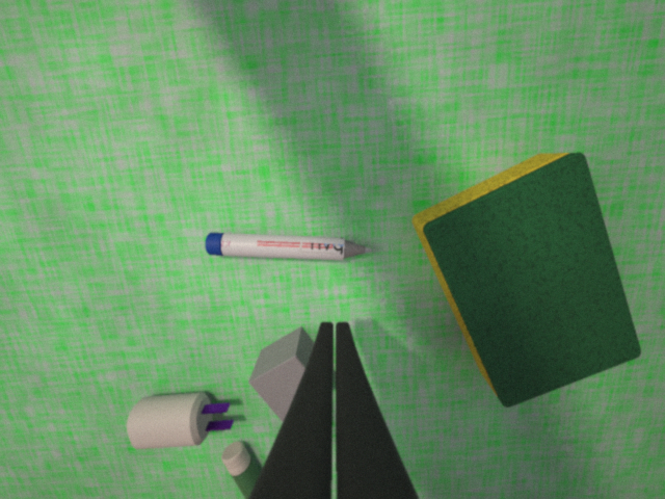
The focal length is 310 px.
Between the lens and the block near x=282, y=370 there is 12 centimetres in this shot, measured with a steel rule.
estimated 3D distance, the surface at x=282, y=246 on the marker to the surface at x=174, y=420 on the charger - 9 centimetres.
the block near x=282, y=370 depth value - 12 centimetres.
